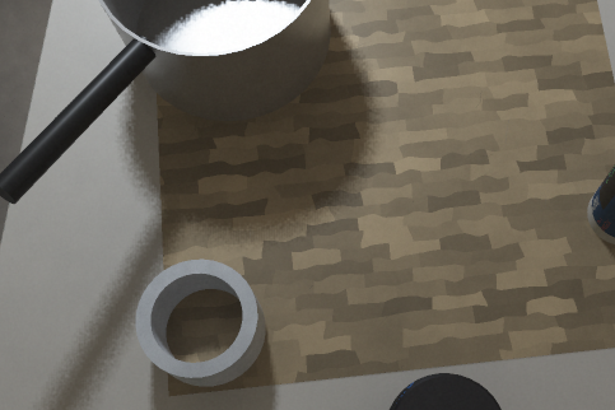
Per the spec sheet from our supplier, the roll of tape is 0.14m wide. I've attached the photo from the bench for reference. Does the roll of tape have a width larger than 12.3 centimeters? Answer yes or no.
yes
